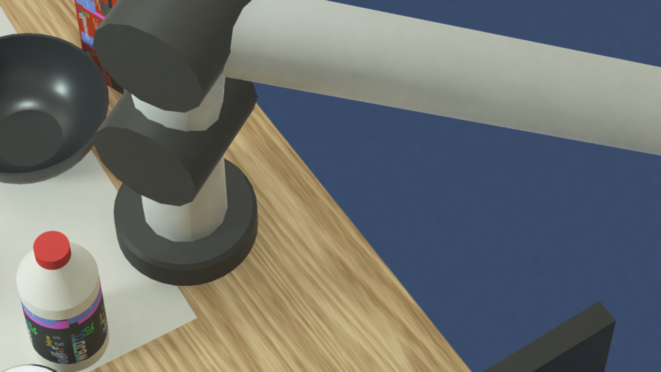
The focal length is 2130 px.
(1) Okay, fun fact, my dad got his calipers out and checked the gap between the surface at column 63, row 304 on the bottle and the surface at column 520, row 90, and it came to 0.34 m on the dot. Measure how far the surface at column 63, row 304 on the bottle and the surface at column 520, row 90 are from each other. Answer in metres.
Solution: 0.34 m
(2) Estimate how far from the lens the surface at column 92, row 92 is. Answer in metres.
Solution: About 1.62 m
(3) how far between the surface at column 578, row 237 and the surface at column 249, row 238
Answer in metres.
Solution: About 0.95 m
